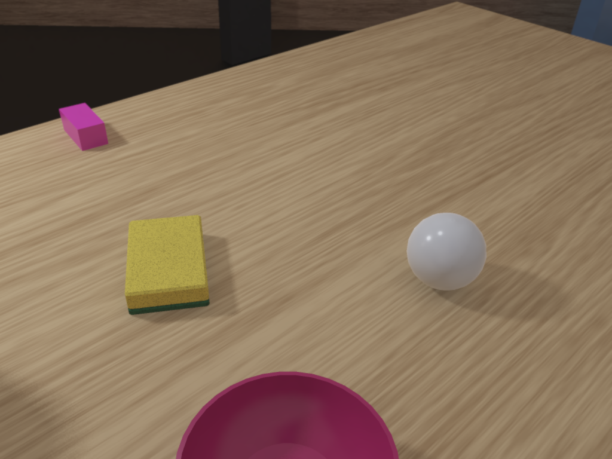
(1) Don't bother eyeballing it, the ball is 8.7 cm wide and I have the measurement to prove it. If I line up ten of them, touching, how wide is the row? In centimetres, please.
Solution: 87 cm
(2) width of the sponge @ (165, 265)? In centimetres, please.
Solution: ~8.8 cm
